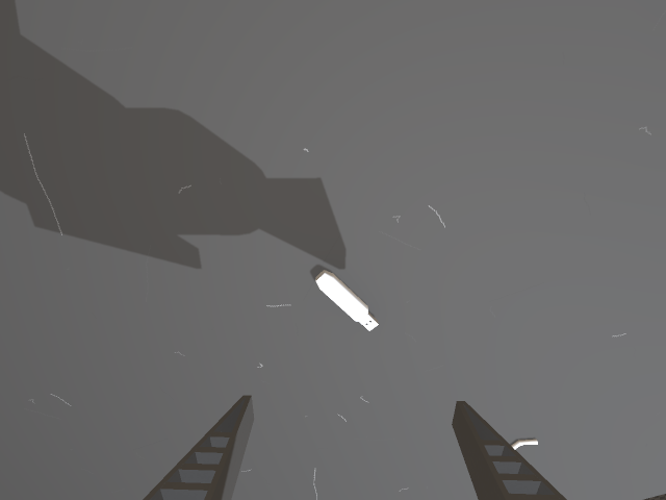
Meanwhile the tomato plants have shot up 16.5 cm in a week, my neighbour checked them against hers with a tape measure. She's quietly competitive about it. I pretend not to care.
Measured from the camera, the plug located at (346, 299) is 19 cm away.
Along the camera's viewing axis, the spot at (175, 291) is 20 cm out.
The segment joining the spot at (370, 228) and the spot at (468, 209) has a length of 5.9 cm.
